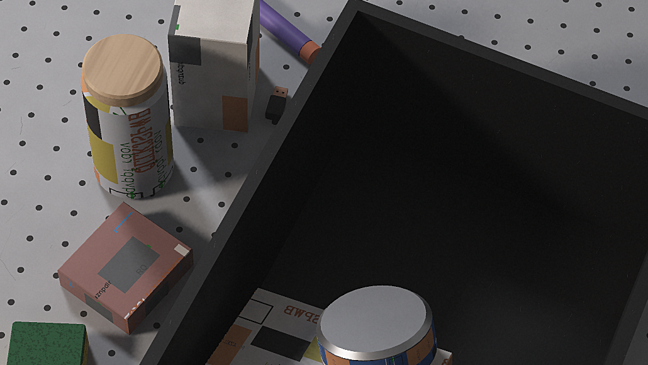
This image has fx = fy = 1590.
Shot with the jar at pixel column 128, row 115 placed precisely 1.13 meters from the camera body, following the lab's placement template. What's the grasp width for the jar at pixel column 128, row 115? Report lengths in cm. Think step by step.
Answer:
Distance from the camera = 113.0 cm (given)
Edge pixels: (86, 119), (169, 112)
Size in the image = √((169 - 86)² + (119 - 112)²) = 83 px
Physical size = distance from the camera × size in the image / focal length = 113.0 × 83 / 1590 = 5.9 cm
